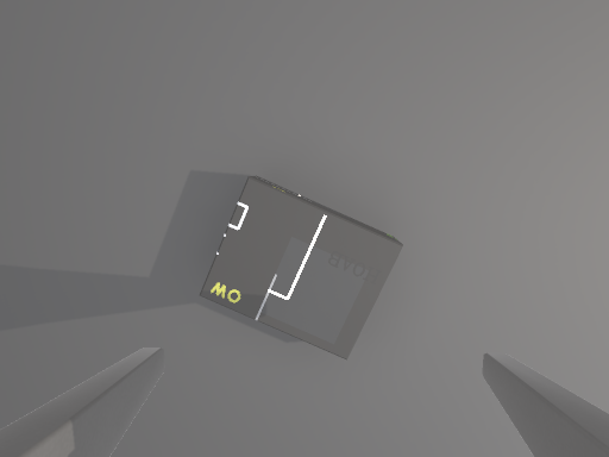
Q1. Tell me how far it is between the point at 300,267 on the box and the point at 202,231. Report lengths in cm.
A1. I'd say 6.1 cm.

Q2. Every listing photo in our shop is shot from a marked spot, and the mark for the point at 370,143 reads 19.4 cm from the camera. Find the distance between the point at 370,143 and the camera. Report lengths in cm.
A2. According to the information above, 19.4 cm.

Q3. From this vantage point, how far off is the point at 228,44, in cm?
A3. It's 19 cm away.

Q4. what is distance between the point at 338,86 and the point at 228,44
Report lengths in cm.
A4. 5.9 cm

